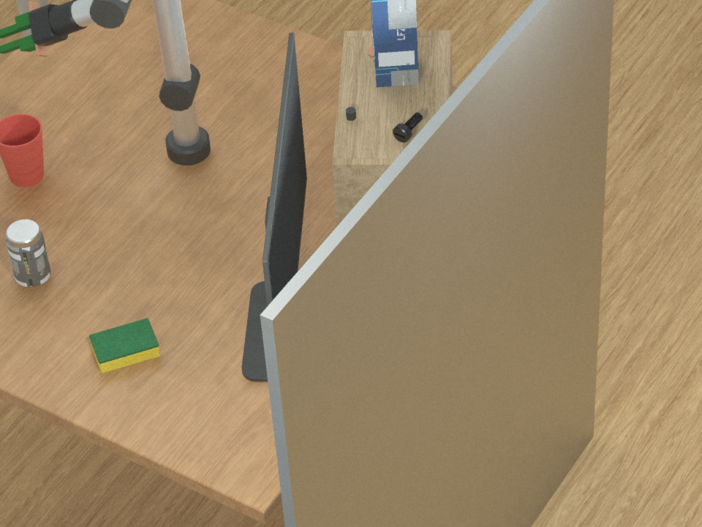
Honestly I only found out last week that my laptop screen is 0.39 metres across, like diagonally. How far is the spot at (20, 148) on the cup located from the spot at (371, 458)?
0.86 metres
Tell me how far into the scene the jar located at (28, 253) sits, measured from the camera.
3.52 metres
